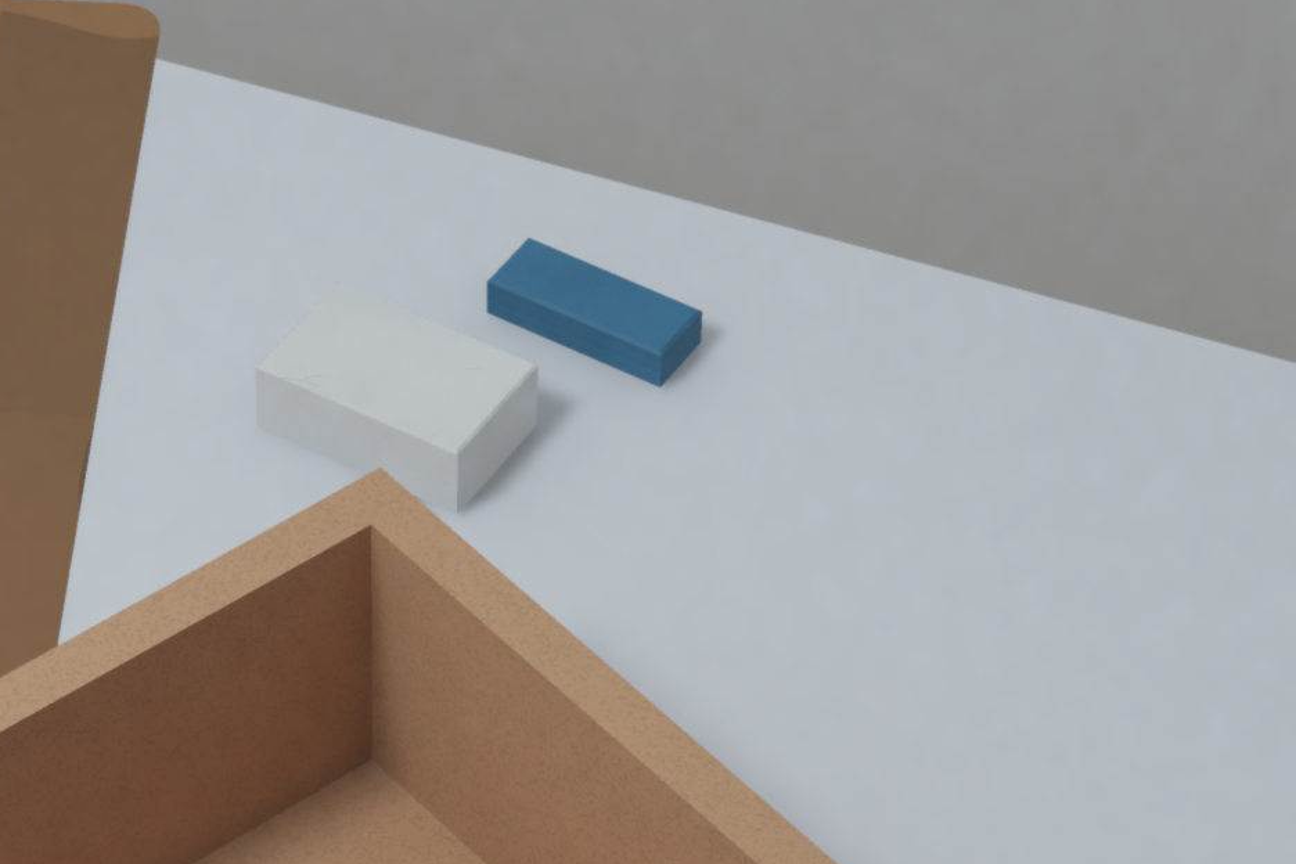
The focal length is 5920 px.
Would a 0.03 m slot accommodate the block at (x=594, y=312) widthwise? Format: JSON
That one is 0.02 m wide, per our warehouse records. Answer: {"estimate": true}
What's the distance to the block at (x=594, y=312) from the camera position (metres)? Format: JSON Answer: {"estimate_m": 1.35}
